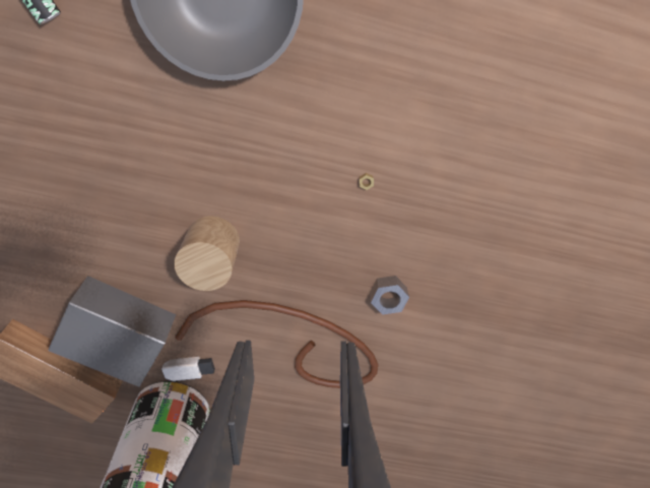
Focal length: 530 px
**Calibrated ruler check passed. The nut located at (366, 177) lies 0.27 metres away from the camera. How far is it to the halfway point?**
0.135 metres.

